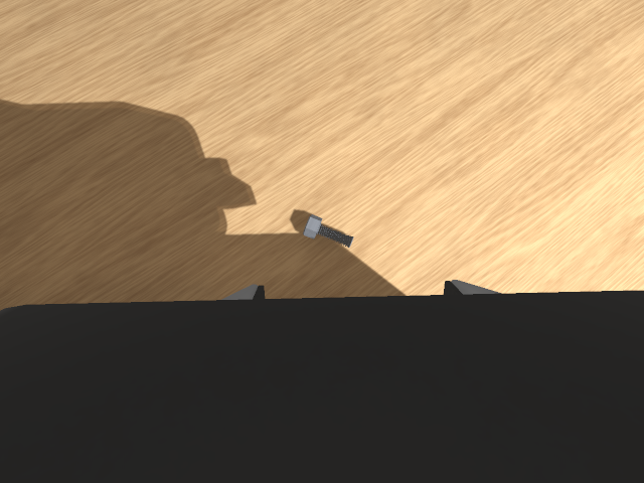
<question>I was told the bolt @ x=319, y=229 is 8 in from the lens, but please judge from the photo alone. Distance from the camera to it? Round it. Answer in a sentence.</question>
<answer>I'd say 7 in.</answer>
